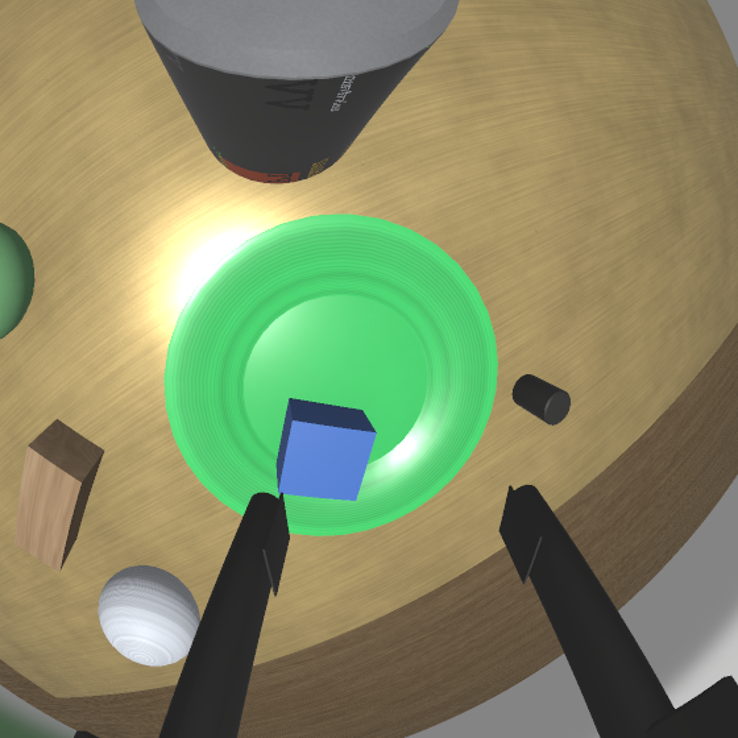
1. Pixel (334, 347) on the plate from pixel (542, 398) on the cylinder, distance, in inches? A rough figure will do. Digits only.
5
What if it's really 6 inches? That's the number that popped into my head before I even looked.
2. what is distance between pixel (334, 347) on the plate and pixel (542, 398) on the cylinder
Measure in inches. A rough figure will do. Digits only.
5
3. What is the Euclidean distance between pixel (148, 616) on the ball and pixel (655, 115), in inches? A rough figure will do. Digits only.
20
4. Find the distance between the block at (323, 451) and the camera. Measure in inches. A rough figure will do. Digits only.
6
